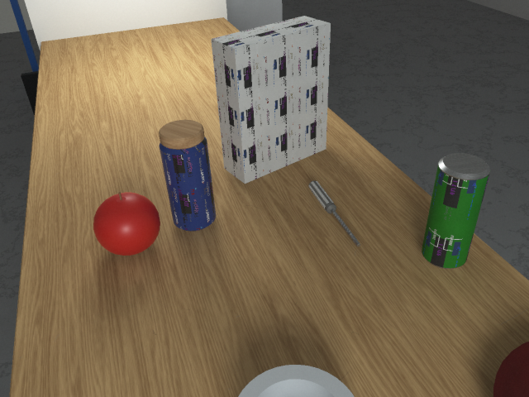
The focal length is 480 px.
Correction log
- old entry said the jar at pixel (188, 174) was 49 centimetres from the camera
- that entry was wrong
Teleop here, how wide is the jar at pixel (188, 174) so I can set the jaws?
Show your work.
Distance from the camera ≈ 61.4 cm
Opposite edges: (165, 178), (210, 172)
Size in pixels = √((210 - 165)² + (178 - 172)²) = 45 px
Real size = distance from the camera × size in pixels / focal length = 61.4 × 45 / 480 = 5.8 cm
